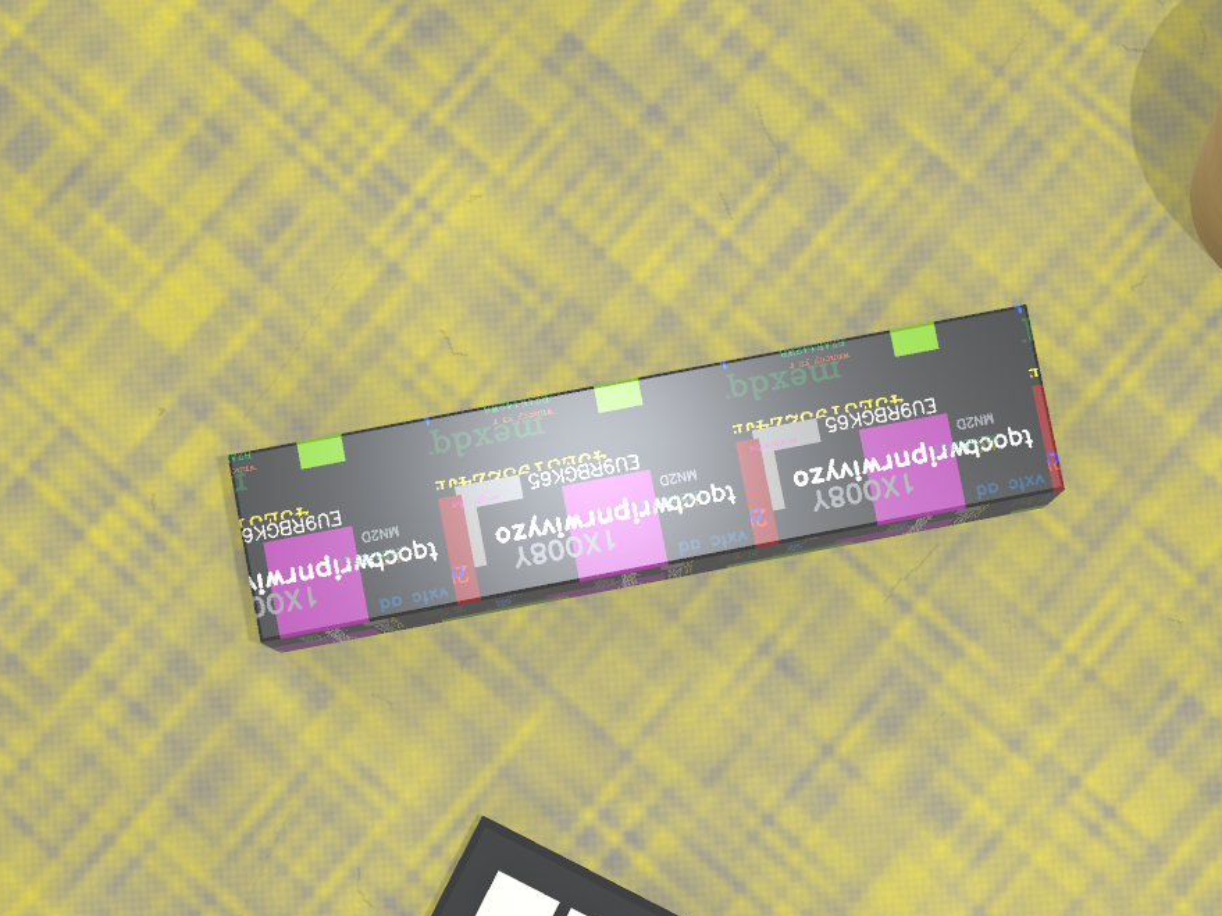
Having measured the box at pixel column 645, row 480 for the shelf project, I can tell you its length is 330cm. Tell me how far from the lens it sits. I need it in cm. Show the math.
330cm can't be right, so I'll go by the picture.
True span ≈ 18.6 cm
Edges: (245, 555), (1046, 404)
Span in the image = sqrt((1046 - 245)^2 + (555 - 404)^2) = 815 px
Focal length ≈ 3010 px
Distance = focal length * true span / span in the image = 3010 * 18.6 / 815 = 68.7 cm
